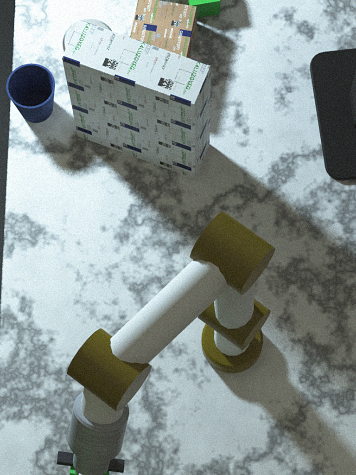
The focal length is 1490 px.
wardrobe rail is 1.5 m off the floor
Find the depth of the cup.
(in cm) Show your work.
Physical size ~ 7.3 cm
Opposite edges: (7, 93), (54, 93)
Apparent size = 54 - 7 = 47 px
Depth = focal length * physical size / apparent size = 1490 * 7.3 / 47 = 231.4 cm
